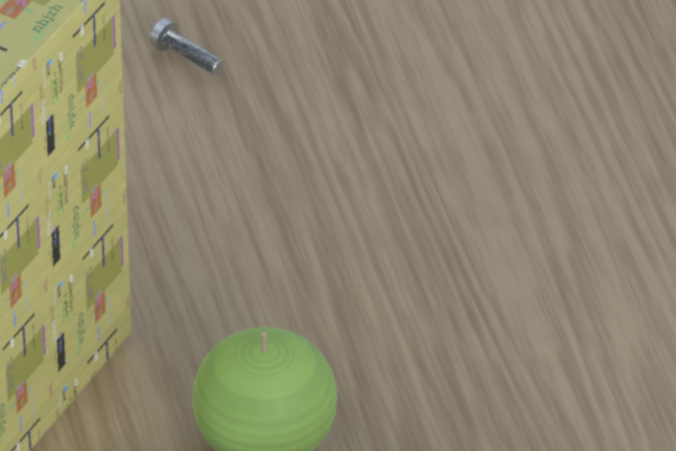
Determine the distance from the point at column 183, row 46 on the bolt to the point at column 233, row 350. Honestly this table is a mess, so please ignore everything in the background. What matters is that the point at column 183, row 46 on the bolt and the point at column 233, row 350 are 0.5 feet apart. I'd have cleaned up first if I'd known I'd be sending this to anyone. 0.5 feet
